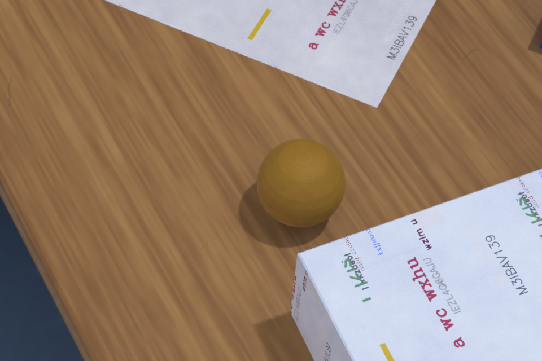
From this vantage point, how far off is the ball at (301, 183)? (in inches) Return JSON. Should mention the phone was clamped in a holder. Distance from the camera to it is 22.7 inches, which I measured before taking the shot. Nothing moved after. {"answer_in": 22.7}
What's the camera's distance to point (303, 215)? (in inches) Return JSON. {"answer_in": 23}
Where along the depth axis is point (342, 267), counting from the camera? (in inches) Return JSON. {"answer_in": 21}
